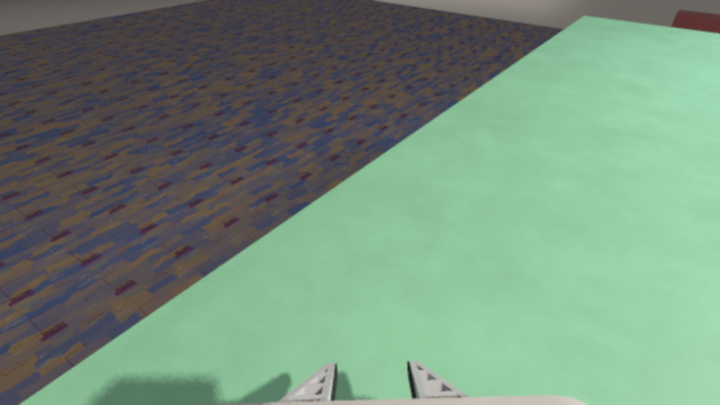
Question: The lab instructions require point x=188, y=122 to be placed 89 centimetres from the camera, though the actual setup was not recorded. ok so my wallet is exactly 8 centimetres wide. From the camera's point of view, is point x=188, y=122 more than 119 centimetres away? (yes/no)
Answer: Yes.

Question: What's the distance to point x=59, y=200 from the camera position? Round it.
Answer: Approx. 162 centimetres.

